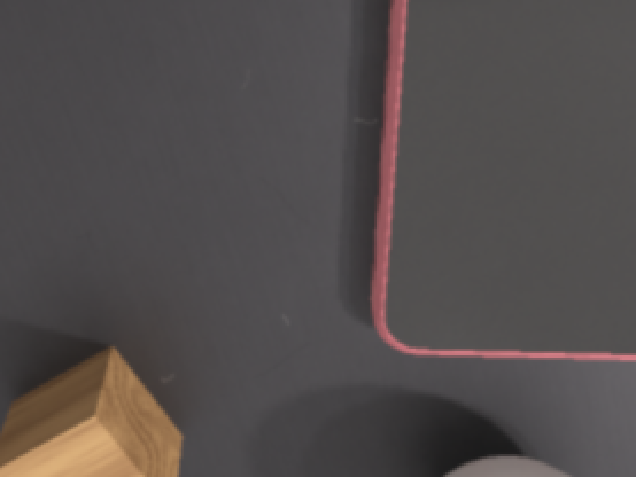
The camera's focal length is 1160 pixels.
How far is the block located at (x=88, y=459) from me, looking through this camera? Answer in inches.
The camera is separated from the block located at (x=88, y=459) by 8.8 in.
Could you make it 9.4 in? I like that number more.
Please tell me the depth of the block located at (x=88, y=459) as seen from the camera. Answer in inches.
The range from the camera to the block located at (x=88, y=459) is 8.8 in.
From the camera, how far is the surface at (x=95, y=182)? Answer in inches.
Along the camera's viewing axis, the surface at (x=95, y=182) is 8.9 in out.
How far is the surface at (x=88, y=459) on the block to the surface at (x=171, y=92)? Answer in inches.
From the surface at (x=88, y=459) on the block to the surface at (x=171, y=92) it is 2.9 in.
